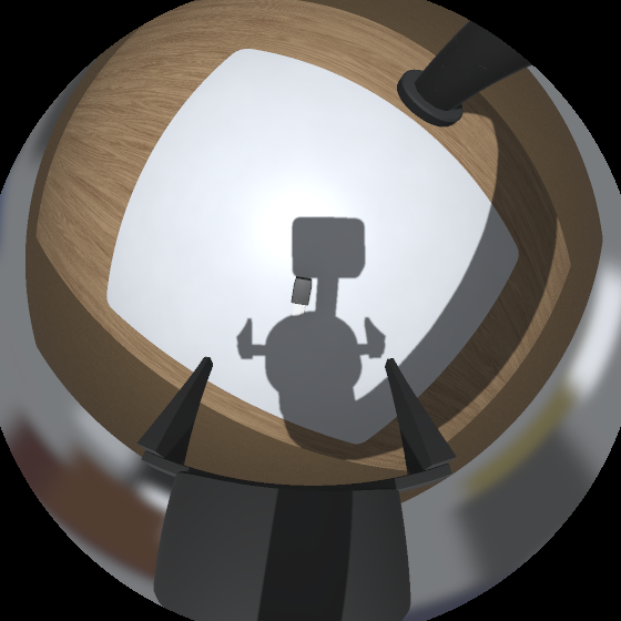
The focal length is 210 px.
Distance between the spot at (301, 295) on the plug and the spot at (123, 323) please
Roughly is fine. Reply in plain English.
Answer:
Looks like 30 cm.
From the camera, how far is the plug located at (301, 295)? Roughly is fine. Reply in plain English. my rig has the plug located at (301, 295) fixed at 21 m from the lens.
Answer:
That 21 m doesn't fit this picture. I'd estimate 21 cm.
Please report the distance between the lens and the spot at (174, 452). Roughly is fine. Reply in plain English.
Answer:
Somewhere near 6 cm.
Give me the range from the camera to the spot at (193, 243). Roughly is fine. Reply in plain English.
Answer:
It's 20 cm away.
